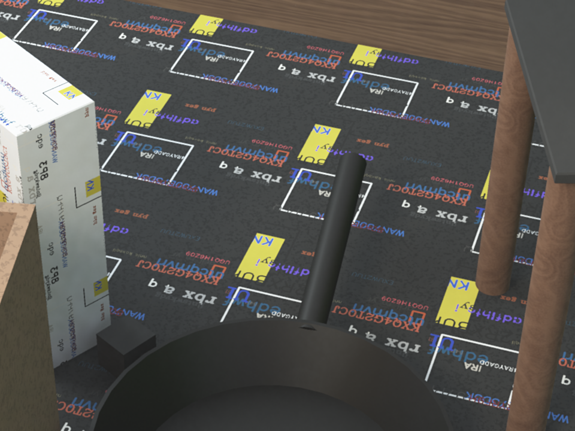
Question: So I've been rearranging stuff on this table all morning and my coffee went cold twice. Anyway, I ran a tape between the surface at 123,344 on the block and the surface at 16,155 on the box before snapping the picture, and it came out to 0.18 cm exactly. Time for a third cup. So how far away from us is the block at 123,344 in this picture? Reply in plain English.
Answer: It's about 1.055 m away.

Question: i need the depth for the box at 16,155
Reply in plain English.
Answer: It's roughly 0.951 m from the lens.

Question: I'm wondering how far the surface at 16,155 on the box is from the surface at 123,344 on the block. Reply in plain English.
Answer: Roughly 0.176 m. The 0.18 cm figure must have the wrong number or unit.

